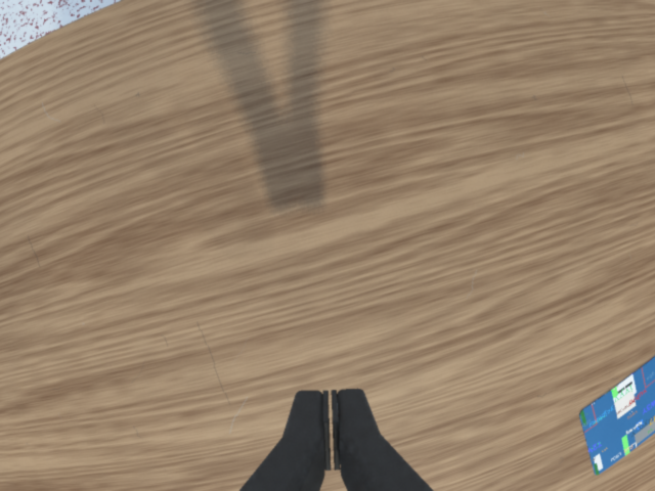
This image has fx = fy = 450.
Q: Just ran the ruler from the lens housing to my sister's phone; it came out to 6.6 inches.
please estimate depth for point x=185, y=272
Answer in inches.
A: 7.2
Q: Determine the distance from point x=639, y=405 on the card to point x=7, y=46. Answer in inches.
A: 54.5
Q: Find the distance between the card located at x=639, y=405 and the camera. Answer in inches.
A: 8
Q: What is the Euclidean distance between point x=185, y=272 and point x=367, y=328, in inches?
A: 3.2
